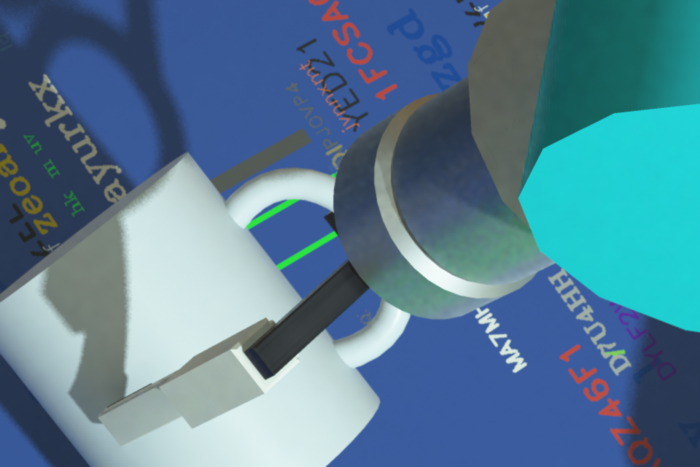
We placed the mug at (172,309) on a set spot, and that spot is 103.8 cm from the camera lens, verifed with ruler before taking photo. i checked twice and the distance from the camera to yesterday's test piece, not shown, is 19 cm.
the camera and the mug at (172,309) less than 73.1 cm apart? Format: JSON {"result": false}
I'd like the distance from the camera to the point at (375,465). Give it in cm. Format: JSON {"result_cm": 126.1}
